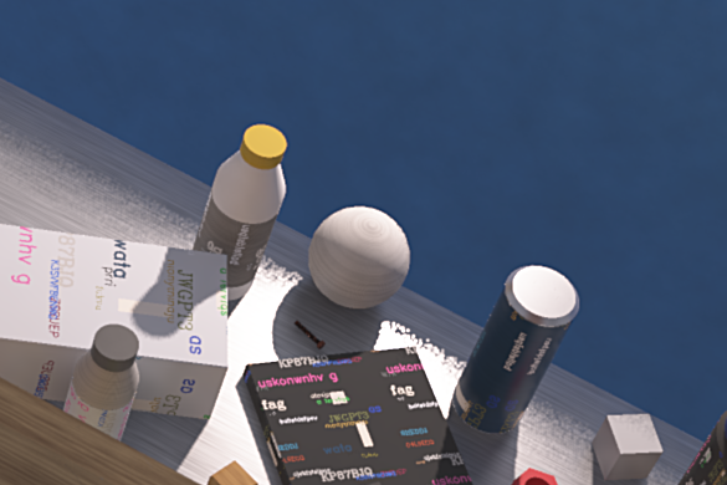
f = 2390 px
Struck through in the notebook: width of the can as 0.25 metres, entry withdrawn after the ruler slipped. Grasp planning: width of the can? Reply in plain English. The physical width of the can comes out to 0.05 metres.
